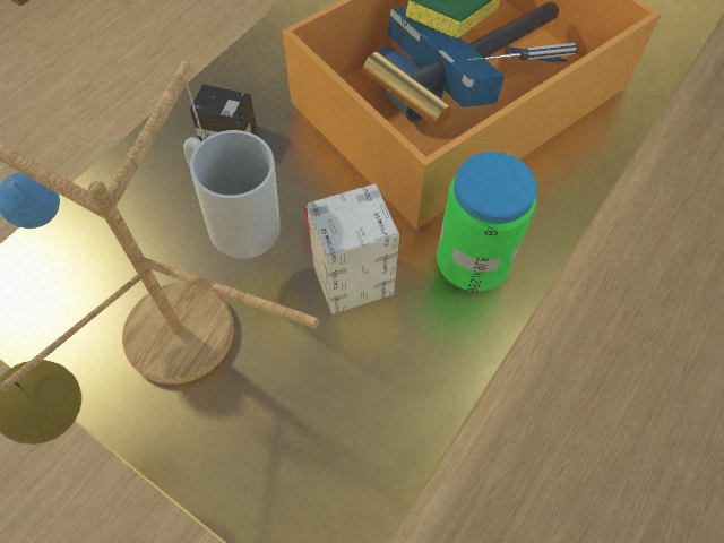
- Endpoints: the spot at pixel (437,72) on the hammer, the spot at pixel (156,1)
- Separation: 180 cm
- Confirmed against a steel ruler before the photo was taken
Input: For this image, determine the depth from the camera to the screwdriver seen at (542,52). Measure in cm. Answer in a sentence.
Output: Seen from the camera, the screwdriver seen at (542,52) lies at a depth of 82.1 cm.
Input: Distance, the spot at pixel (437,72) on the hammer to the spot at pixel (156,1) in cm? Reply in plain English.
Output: Straight-line distance, the spot at pixel (437,72) on the hammer to the spot at pixel (156,1): 180 cm.
